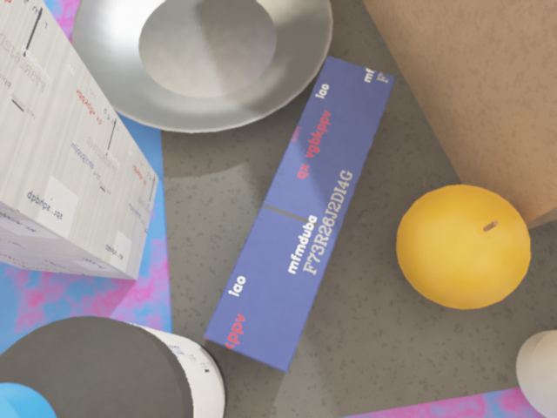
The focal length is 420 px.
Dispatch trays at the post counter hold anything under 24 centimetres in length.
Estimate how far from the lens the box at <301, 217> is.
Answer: 22.8 centimetres
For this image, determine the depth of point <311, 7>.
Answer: 30.6 centimetres
